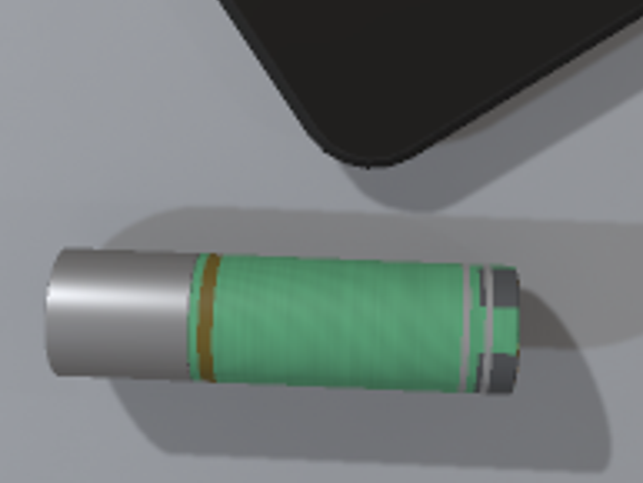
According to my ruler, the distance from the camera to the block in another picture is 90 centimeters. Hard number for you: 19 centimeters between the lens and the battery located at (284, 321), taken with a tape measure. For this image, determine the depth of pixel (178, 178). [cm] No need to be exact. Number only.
21

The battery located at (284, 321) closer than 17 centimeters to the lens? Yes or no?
no

